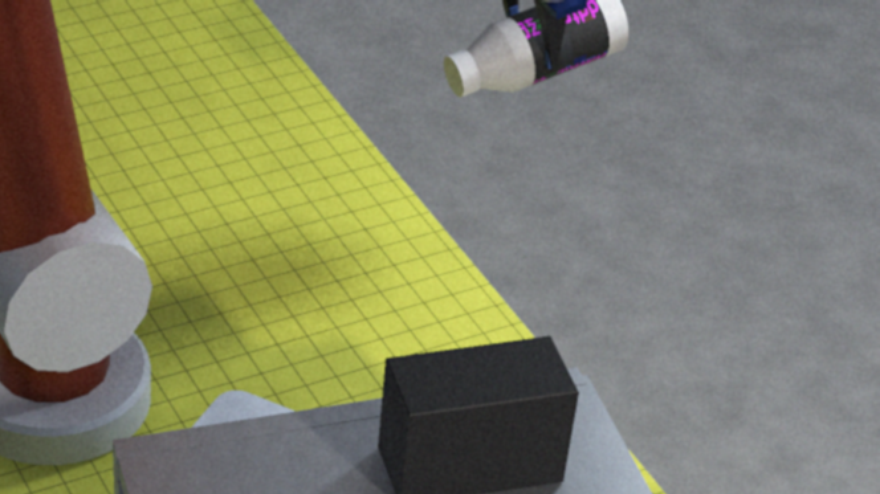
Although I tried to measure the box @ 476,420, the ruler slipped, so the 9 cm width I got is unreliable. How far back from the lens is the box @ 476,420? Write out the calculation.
Real size ≈ 11.0 cm
Opposite edges: (380, 433), (575, 406)
Size in the image = sqrt((575 - 380)^2 + (433 - 406)^2) = 197 px
Focal length ≈ 2060 px
Distance from the camera = focal length * real size / size in the image = 2060 * 11.0 / 197 = 115.0 cm
